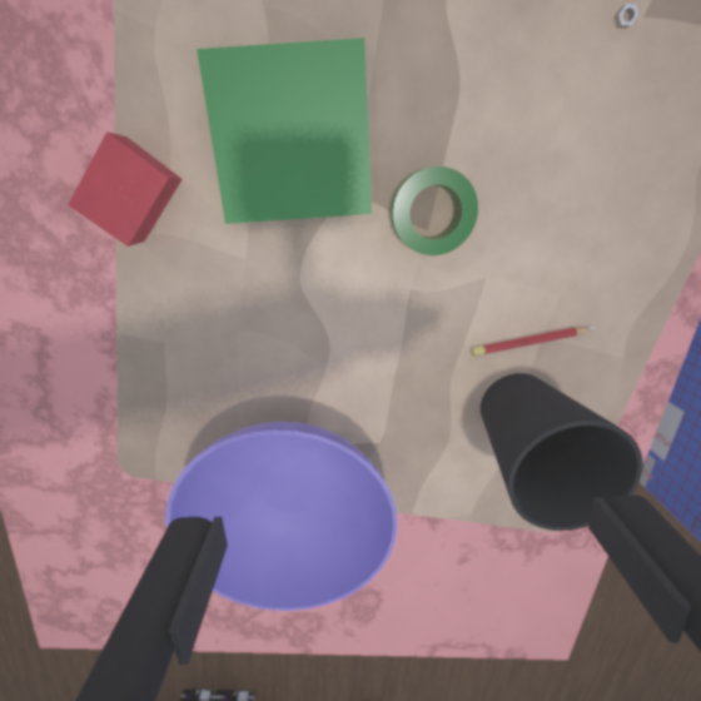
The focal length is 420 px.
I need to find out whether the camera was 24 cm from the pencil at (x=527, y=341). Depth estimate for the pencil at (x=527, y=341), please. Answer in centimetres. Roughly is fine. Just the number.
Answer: 30
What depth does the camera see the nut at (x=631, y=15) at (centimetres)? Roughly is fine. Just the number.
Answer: 24
